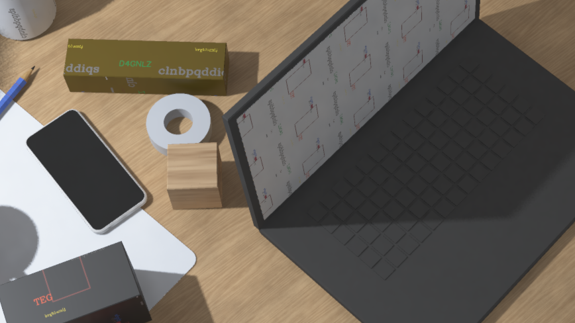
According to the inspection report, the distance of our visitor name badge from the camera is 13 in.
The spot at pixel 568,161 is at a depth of 51 in.
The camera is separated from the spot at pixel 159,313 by 49 in.
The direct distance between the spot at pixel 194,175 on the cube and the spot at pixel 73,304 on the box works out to 7 in.
